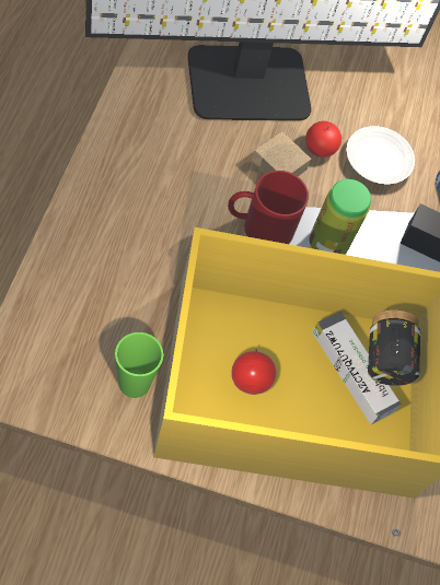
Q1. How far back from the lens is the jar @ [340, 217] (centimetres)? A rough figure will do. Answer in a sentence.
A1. The jar @ [340, 217] sits 145cm from the camera.

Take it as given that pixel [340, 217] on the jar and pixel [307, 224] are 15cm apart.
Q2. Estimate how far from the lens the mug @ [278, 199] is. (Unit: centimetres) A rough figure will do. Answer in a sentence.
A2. The range from the camera to the mug @ [278, 199] is 160cm.

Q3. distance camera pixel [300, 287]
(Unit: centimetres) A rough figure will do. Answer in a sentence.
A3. The distance between the lens and pixel [300, 287] is 148cm.

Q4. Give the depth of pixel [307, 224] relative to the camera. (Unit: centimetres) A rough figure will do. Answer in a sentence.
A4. The distance between the lens and pixel [307, 224] is 162cm.

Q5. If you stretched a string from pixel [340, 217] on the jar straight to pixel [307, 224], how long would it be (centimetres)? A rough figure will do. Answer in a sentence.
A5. The 3D distance between pixel [340, 217] on the jar and pixel [307, 224] comes to 15cm.

